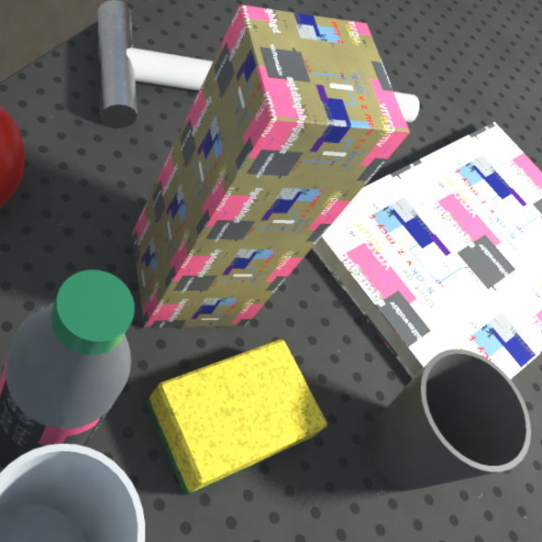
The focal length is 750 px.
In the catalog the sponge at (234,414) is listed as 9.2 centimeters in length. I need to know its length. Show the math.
Physical size ≈ 9.2 cm (given)
No estimate is needed, so the answer is 9.2 cm.
